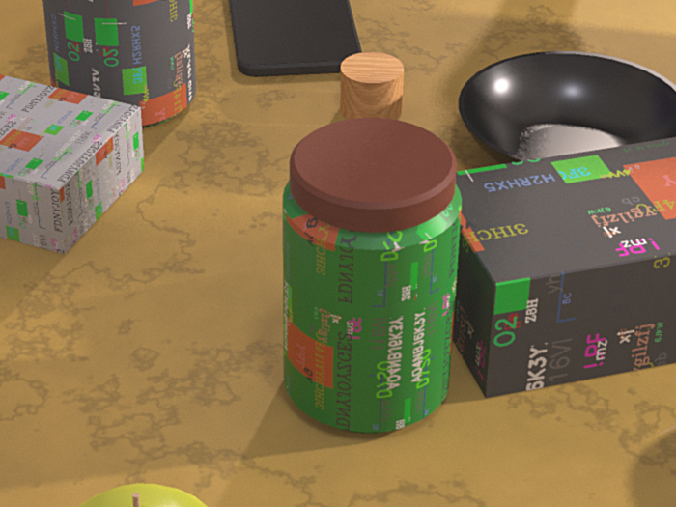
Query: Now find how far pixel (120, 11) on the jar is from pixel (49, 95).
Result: Looks like 0.059 m.
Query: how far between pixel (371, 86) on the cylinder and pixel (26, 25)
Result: Close to 0.245 m.
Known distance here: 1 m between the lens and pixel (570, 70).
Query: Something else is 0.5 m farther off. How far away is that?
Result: That would be 1.5 m.
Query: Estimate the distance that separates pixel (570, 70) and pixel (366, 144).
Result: I get 0.294 m.
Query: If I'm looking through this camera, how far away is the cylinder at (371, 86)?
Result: The depth is 0.976 m.
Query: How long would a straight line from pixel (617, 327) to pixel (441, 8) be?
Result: 0.373 m
